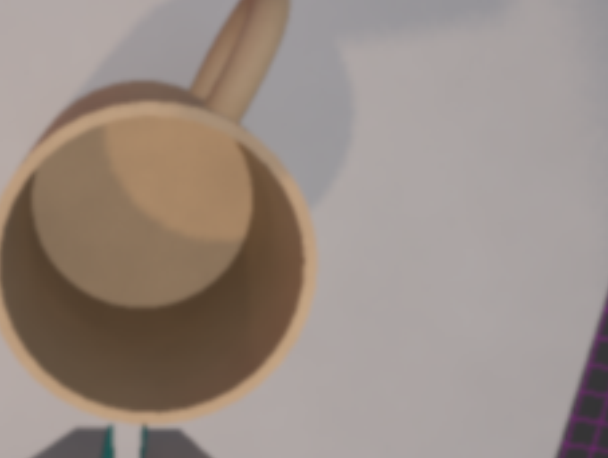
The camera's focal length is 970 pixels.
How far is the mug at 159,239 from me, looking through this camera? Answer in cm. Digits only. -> 31.6
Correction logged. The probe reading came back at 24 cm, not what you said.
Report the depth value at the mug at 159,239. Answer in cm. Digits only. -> 24
